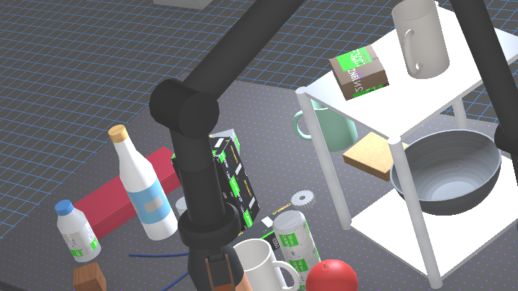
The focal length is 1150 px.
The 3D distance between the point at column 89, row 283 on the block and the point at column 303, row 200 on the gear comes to 1.3 ft.
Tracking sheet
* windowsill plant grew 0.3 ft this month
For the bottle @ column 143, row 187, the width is 0.2 ft.
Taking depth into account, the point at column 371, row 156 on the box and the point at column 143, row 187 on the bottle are 1.3 ft apart.
